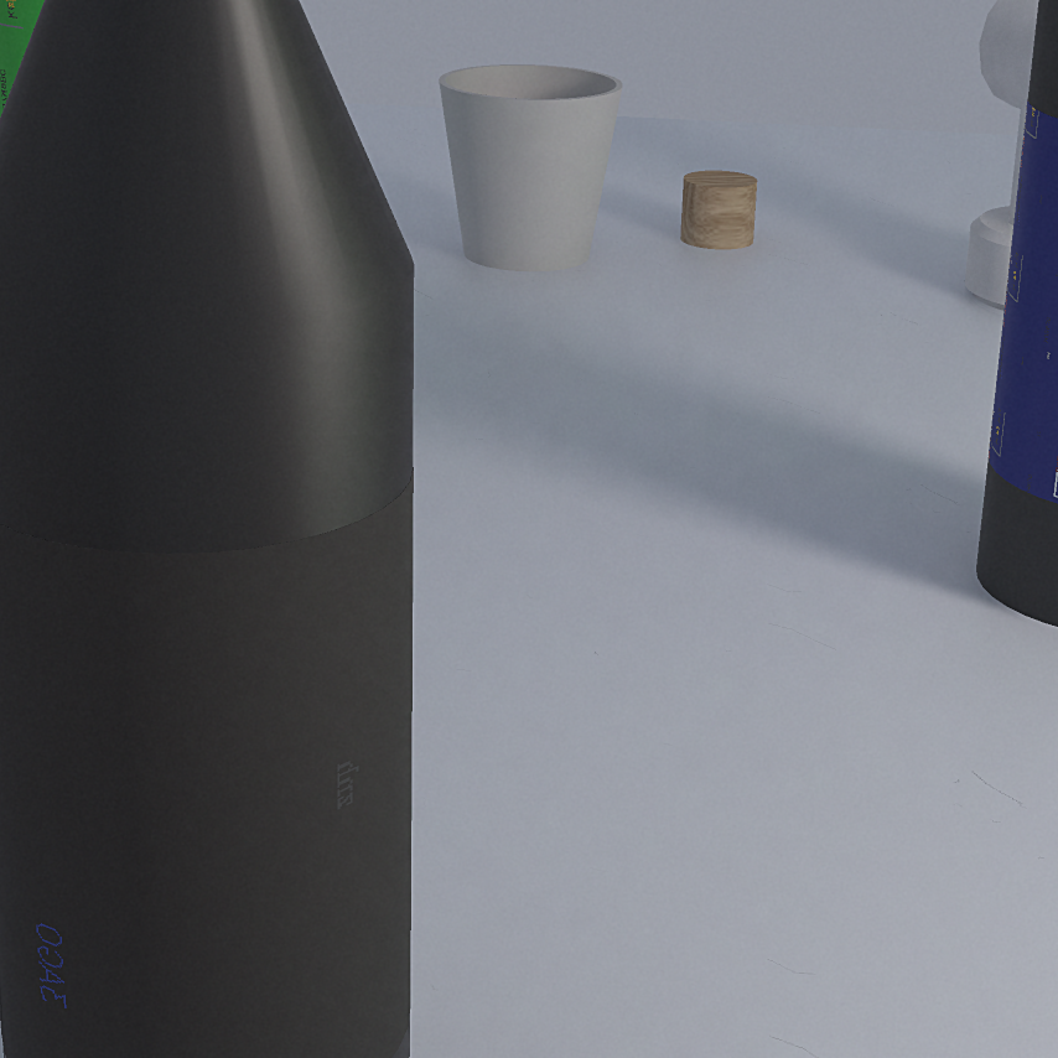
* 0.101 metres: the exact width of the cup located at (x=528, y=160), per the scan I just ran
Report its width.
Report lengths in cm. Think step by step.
Real span = 10.1 cm (your figure)
There's nothing to calculate: the width is 10.1 cm.
